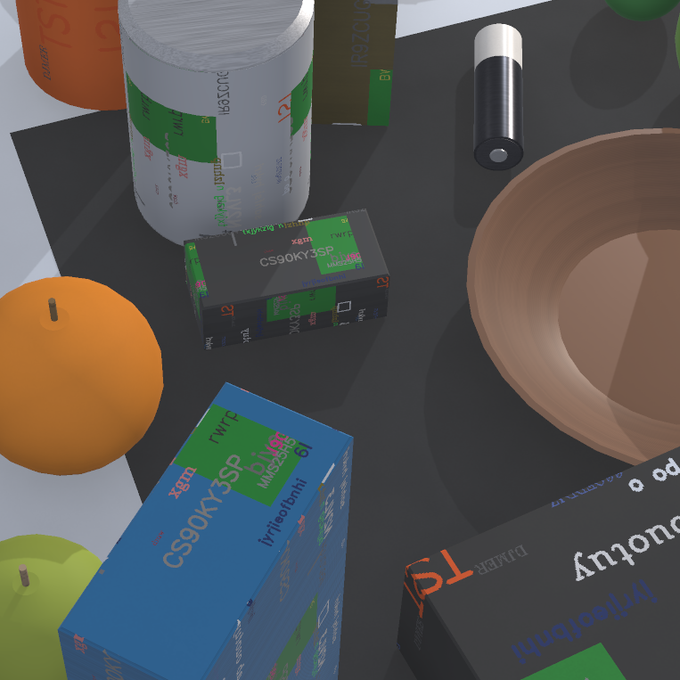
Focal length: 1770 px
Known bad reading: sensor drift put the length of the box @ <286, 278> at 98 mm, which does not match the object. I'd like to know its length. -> Approx. 77 mm
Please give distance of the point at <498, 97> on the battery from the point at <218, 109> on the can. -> Approx. 152 mm
